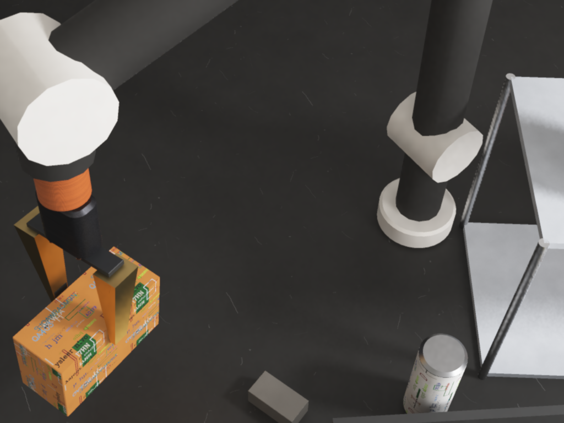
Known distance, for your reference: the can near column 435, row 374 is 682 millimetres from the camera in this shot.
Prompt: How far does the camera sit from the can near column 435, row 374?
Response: 682 millimetres

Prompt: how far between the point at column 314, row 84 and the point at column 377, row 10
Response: About 175 millimetres

